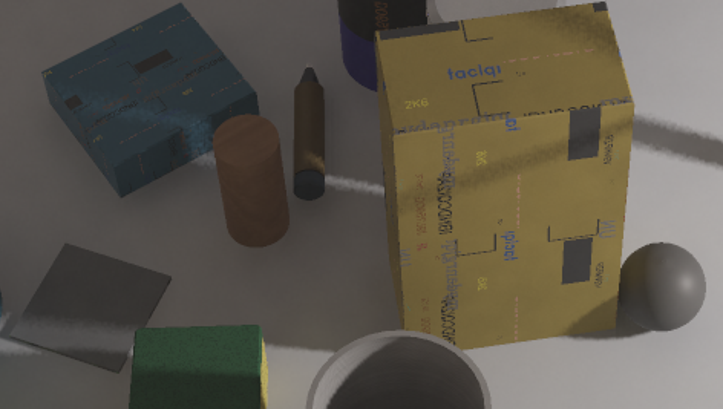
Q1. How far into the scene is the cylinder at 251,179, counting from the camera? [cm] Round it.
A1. ~99 cm.

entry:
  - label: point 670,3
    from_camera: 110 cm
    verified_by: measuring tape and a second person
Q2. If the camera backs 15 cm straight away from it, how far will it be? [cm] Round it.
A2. 125 cm.

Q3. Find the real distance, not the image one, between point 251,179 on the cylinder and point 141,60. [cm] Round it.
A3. ~12 cm.

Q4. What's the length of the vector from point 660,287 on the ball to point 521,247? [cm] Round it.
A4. ~8 cm.

